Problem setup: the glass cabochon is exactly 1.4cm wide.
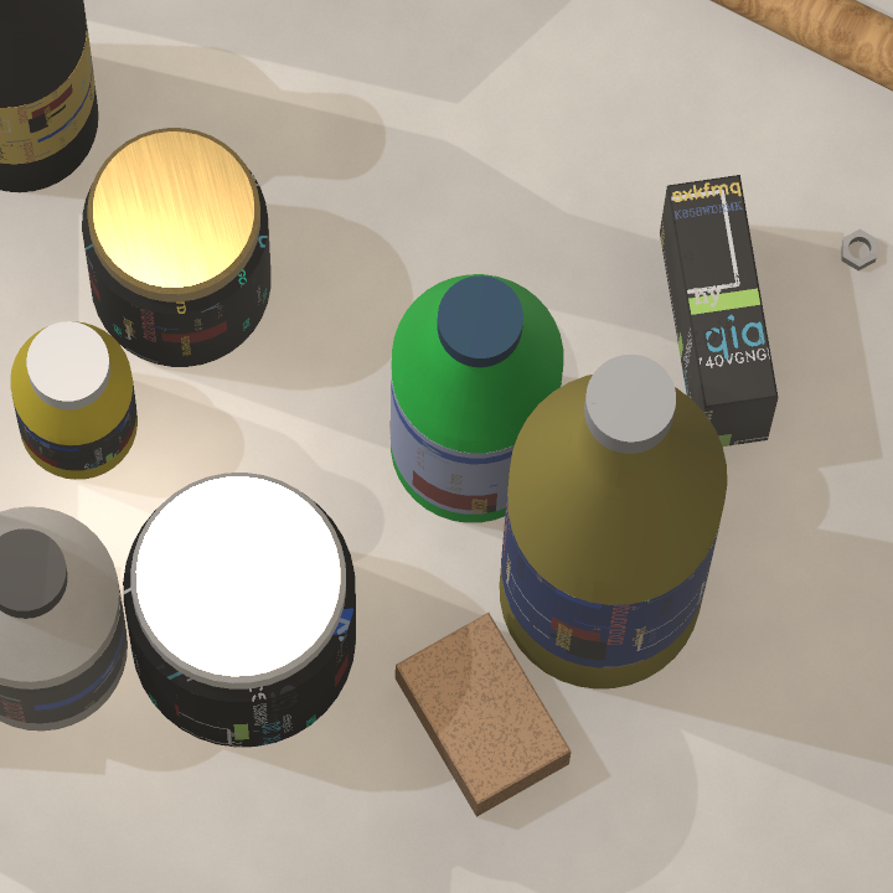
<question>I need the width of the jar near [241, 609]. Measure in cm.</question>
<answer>8</answer>
